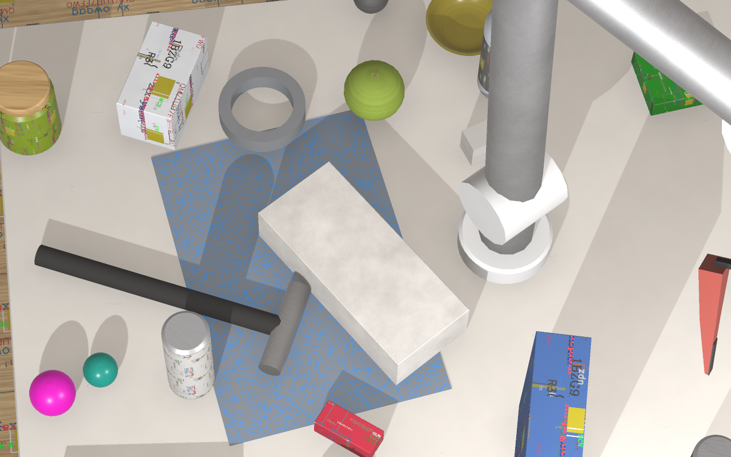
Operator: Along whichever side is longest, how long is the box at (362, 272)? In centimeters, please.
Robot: 26
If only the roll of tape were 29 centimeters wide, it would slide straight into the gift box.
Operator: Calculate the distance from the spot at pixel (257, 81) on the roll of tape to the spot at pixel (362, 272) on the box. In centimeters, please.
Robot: 31
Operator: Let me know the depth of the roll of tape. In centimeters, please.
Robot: 259
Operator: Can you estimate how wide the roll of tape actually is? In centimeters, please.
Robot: 10
